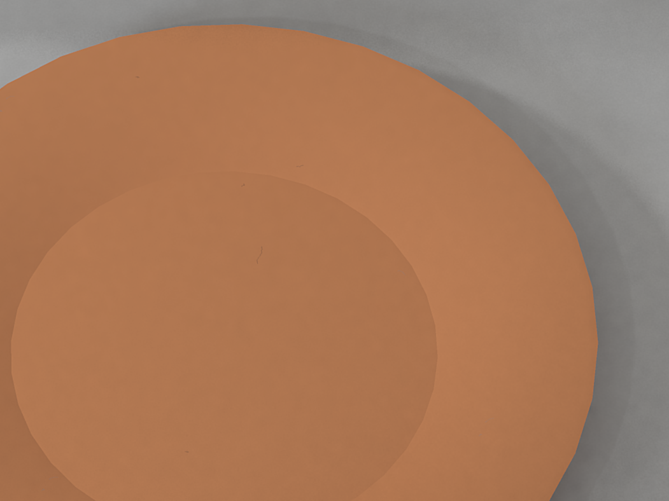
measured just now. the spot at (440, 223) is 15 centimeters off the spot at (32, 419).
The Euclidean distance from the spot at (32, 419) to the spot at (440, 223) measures 15 centimeters.
